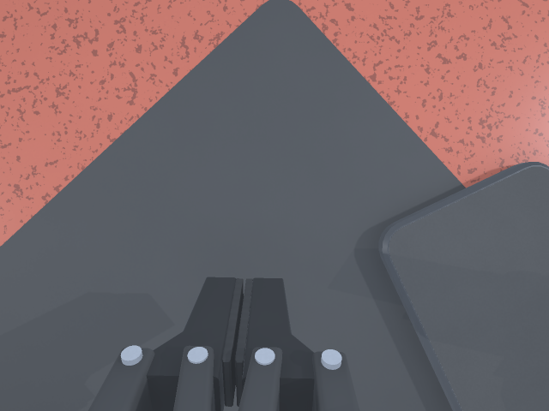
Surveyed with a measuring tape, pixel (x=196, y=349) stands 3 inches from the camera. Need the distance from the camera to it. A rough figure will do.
3 inches.
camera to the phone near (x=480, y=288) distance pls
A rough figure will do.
5 inches.
